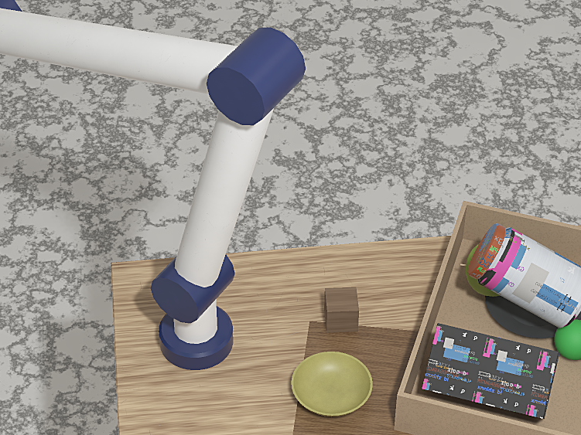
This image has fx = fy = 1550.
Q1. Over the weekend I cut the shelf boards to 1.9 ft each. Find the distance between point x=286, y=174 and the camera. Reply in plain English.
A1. Point x=286, y=174 sits about 12.2 ft away.

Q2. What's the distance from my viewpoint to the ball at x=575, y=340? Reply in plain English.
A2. The camera is 7 ft from the ball at x=575, y=340.

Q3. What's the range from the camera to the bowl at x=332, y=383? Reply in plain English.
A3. Estimated at 7 ft.

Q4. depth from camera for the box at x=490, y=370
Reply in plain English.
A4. Looks like 6.7 ft.

